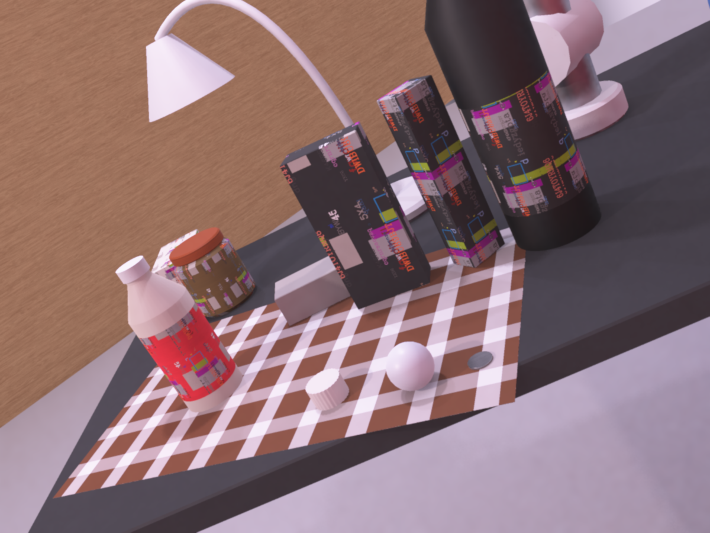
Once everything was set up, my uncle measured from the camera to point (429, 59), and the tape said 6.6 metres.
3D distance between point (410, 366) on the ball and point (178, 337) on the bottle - 0.333 metres
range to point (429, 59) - 6.6 metres
